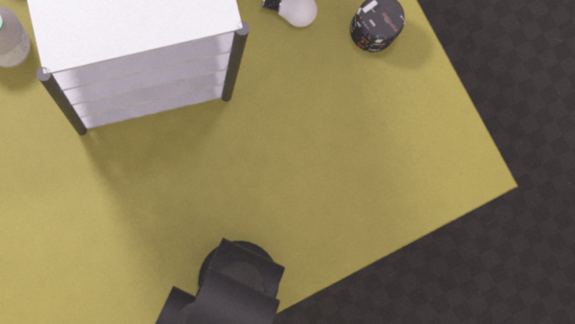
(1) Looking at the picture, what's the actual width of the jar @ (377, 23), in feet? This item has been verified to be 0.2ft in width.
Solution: 0.2ft
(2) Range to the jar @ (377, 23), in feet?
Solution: Approx. 6.4ft
